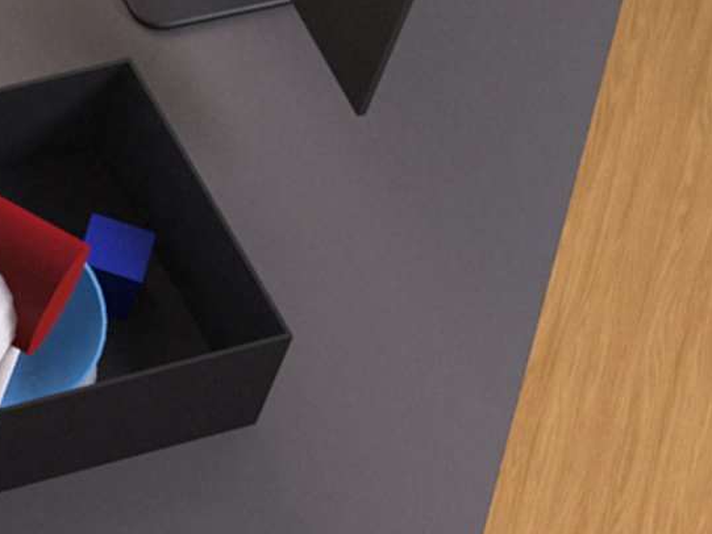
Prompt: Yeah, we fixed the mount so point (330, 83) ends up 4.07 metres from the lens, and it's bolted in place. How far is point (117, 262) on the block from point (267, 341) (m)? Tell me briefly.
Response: Straight line: 0.14 metres.

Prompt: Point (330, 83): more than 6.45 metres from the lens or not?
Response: No.

